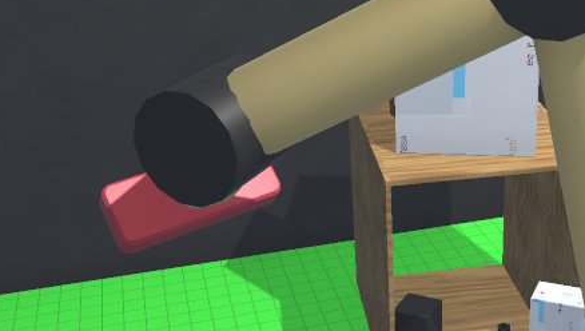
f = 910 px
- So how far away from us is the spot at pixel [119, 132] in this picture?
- Around 131.9 cm.
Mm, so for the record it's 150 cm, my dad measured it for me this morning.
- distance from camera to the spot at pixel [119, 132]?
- It's 150 cm, as stated.
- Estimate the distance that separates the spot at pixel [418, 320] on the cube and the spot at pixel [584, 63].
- 69.8 cm
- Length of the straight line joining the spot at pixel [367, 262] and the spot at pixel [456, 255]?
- 31.3 cm
